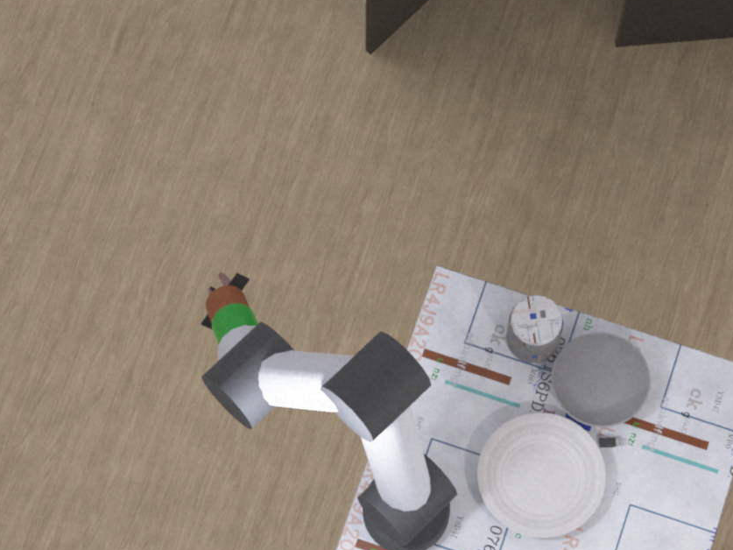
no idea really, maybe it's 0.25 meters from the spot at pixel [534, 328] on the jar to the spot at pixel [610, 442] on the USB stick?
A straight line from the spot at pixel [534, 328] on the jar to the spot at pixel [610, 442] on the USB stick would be 0.22 meters long.
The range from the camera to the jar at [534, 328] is 3.81 meters.
